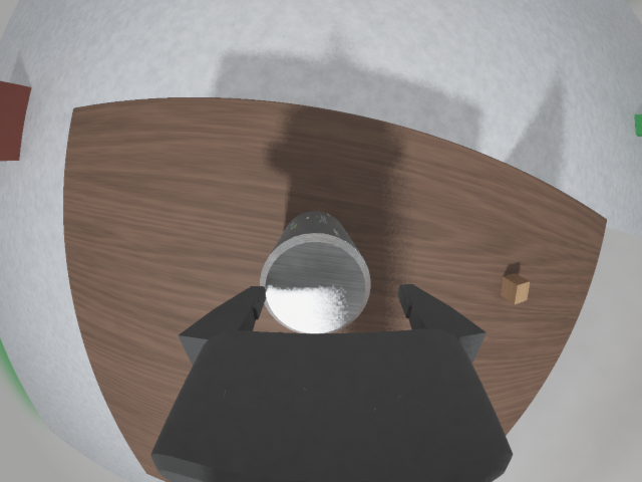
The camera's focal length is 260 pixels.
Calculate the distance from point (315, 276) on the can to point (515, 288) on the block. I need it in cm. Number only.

27

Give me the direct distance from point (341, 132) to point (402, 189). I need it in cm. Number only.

9

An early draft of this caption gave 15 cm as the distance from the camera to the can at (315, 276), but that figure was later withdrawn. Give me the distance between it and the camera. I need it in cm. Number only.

14

